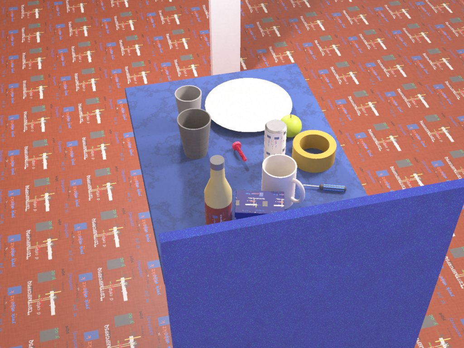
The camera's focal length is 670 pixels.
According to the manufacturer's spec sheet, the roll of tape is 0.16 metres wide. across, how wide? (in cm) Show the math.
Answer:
Actual size ~ 16.0 cm (from the question)
So the width is 16.0 cm.
